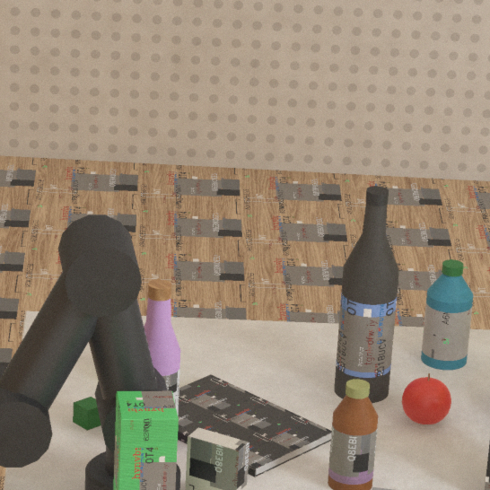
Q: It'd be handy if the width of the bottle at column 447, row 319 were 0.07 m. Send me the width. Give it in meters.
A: 0.06 m
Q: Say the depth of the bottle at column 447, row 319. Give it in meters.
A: 3.62 m
